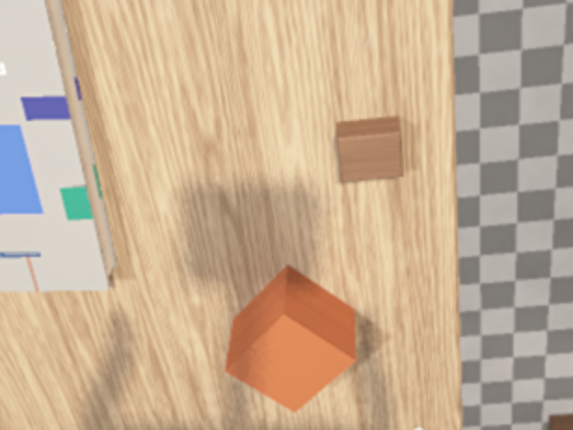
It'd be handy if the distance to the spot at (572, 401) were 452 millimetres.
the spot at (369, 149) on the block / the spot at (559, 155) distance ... 891 millimetres.
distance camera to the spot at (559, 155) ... 1186 millimetres.
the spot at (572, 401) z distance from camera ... 1429 millimetres.
